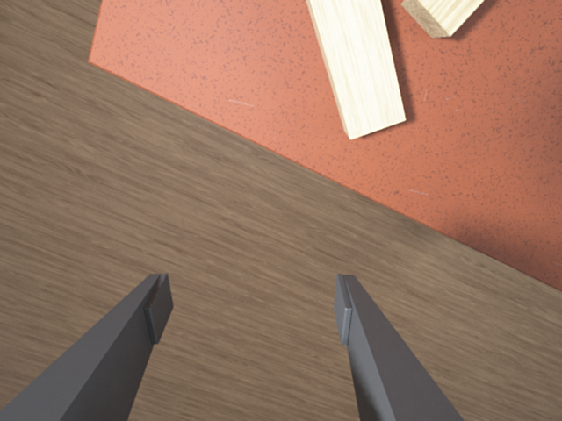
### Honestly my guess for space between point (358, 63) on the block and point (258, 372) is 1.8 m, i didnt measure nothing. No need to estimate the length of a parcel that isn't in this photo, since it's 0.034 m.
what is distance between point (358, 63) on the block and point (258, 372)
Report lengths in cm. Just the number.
164

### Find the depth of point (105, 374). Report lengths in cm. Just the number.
8.3

